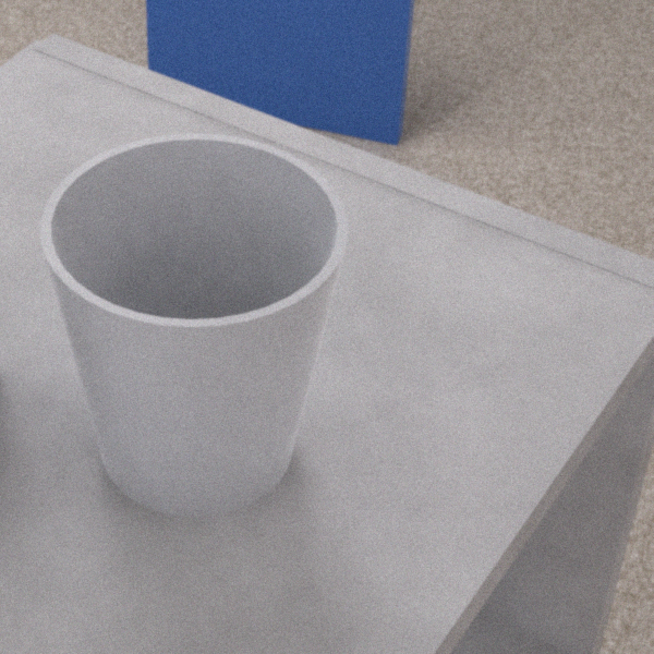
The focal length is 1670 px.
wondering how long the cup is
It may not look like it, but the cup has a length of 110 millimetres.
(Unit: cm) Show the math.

Physical size = 11.0 cm (from the question)
No estimate is needed, so the answer is 11.0 cm.
